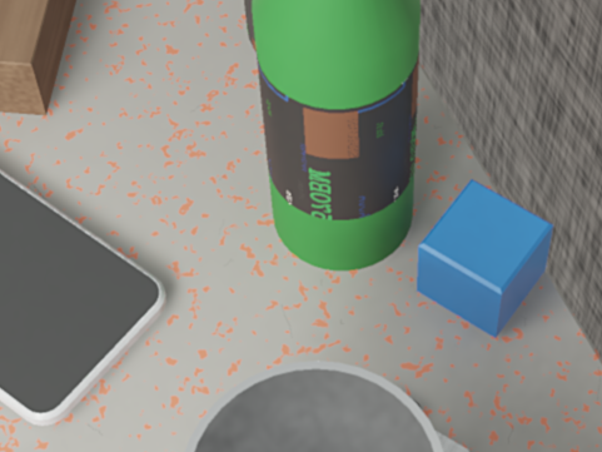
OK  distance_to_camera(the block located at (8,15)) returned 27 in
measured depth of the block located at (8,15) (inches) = 27
